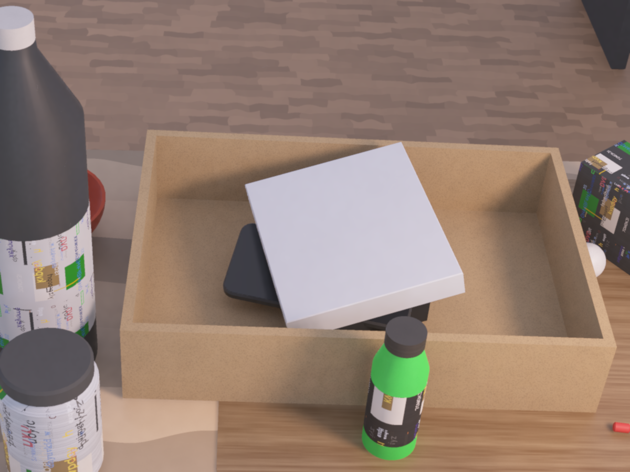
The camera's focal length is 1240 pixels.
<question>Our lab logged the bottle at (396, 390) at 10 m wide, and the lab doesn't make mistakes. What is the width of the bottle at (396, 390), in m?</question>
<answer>That 10 m doesn't fit this picture. I'd estimate 0.041 m.</answer>
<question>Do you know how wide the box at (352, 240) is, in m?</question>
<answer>0.144 m.</answer>
